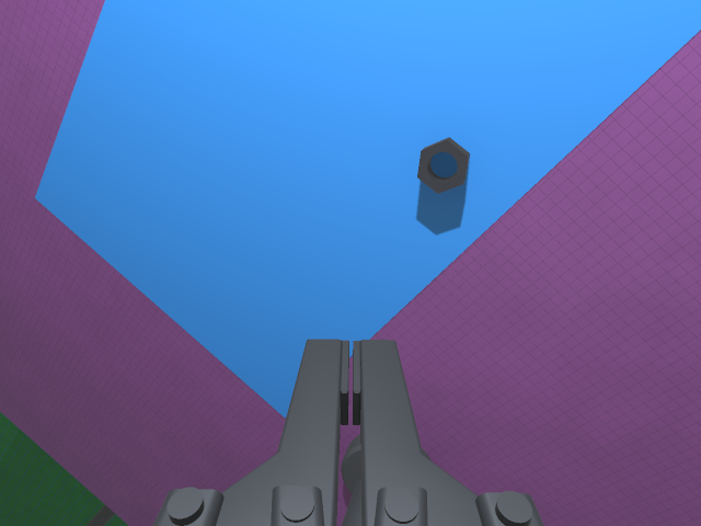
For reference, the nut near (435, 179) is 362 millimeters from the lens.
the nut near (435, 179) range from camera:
362 millimeters
